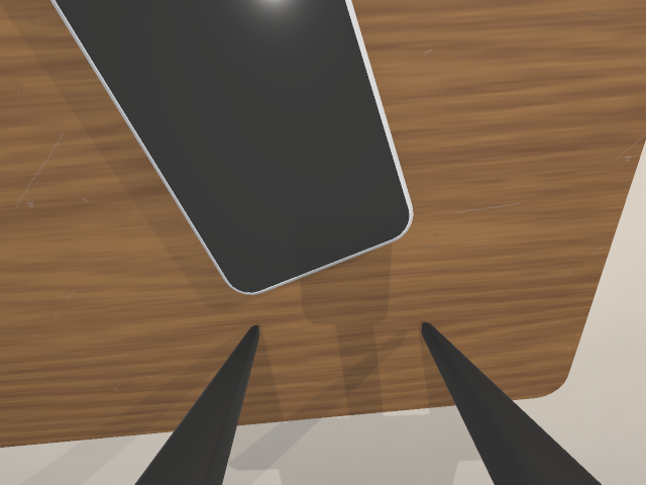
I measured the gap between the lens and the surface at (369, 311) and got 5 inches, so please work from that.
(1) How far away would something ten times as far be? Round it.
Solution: 50 inches
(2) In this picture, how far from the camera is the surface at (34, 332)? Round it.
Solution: Around 5 inches
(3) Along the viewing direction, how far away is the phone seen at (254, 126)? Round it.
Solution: Around 4 inches
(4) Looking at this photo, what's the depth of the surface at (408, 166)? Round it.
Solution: Around 4 inches
